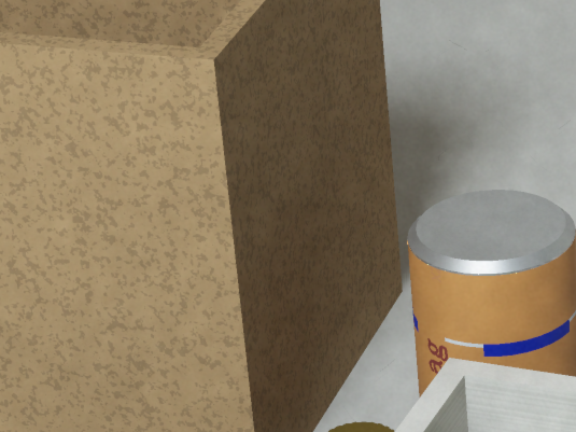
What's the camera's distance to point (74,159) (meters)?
1.22
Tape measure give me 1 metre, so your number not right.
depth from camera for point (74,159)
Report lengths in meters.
1
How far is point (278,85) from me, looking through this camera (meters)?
1.02
